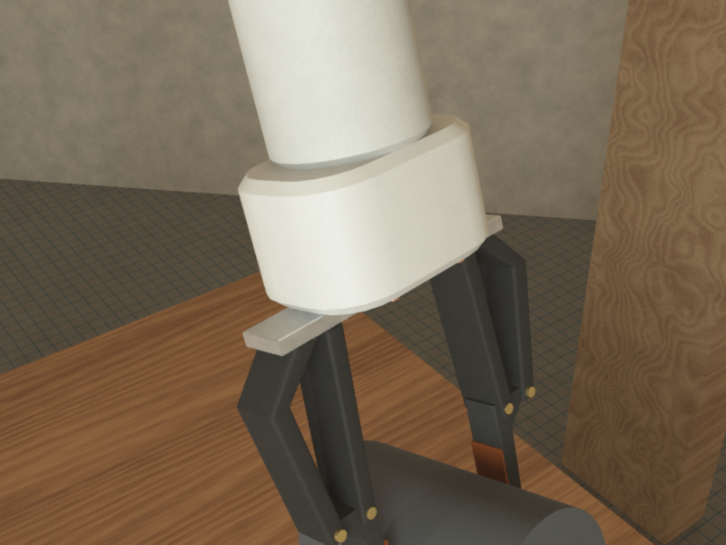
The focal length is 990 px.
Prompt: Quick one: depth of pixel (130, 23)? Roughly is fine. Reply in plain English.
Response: Somewhere near 107 inches.

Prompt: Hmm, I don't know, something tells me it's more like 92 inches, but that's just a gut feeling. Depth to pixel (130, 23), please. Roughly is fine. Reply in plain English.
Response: Maybe 107 inches.

